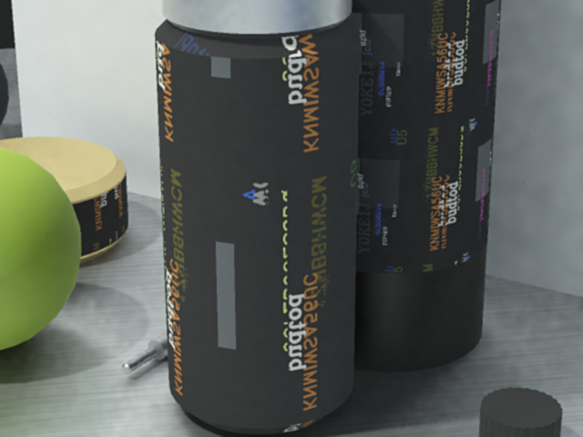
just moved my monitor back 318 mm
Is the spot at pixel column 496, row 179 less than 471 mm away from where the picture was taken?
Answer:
No.
